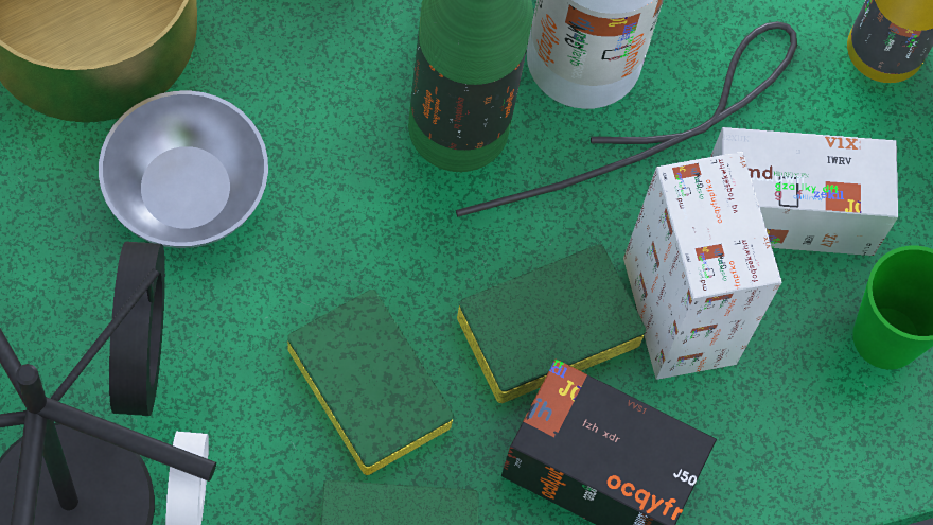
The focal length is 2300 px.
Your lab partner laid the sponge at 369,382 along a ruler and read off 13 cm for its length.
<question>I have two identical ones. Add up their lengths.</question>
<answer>26 cm</answer>
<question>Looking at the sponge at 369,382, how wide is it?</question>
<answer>9 cm</answer>
